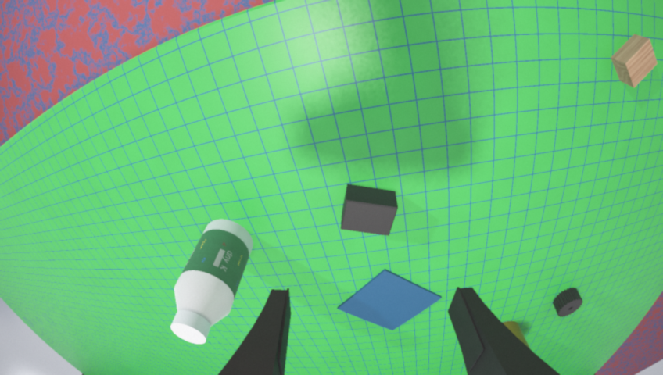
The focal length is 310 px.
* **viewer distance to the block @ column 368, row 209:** 240 mm
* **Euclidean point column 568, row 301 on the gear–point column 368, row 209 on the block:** 320 mm
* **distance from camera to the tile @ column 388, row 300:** 336 mm
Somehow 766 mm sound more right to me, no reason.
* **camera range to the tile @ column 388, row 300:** 336 mm
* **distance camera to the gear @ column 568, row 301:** 311 mm
